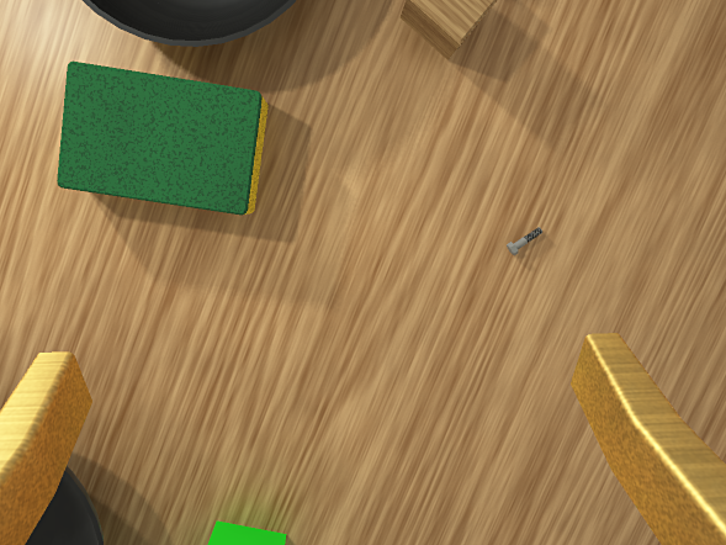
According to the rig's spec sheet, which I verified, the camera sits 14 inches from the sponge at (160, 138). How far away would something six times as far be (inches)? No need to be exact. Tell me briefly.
That comes to 84 inches.

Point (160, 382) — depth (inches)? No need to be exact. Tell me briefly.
The scene depth at point (160, 382) is 16 inches.

